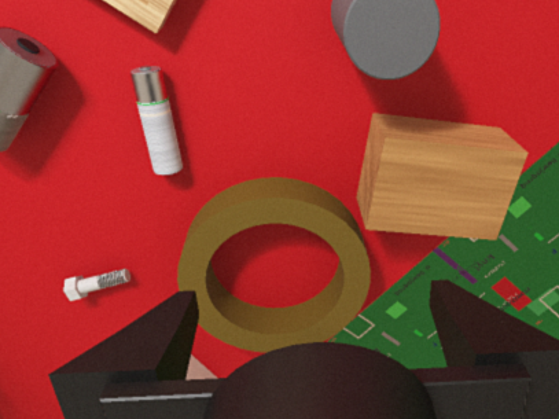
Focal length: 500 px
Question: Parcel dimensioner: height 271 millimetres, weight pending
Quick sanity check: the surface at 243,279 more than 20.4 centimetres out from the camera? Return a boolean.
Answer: True

